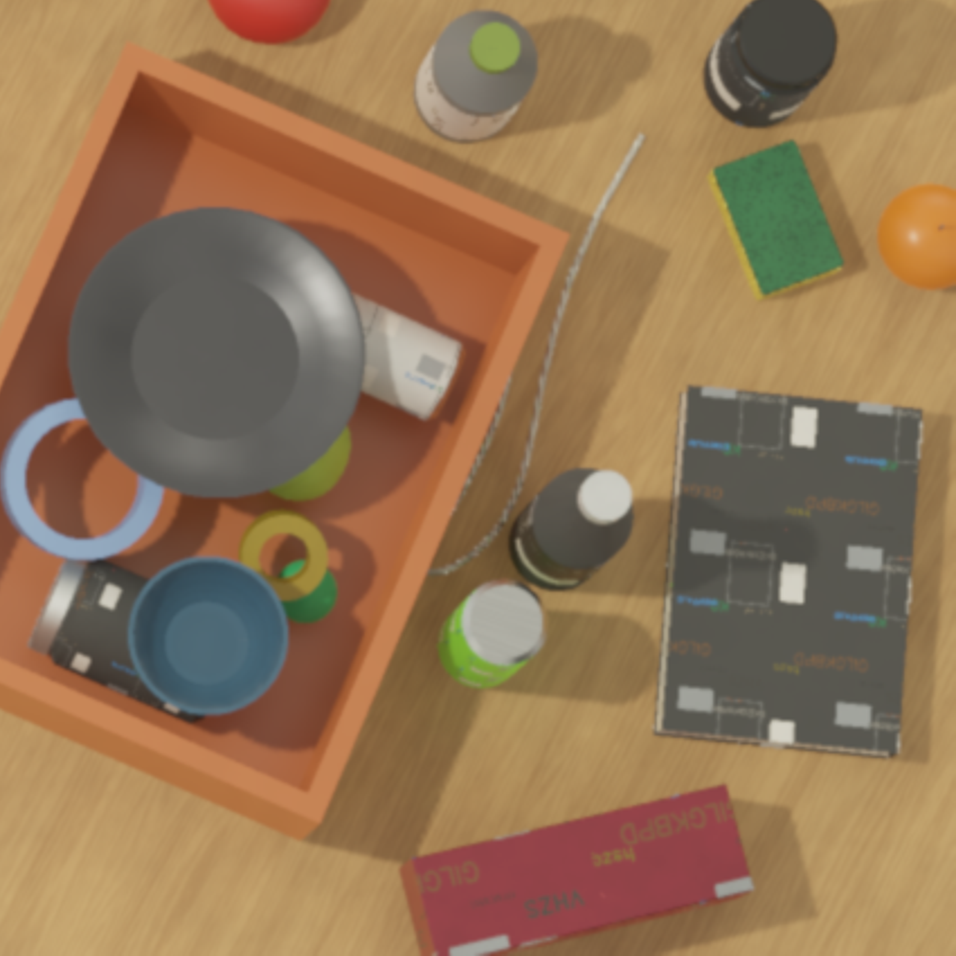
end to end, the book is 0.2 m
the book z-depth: 4.5 m
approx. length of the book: 0.2 m
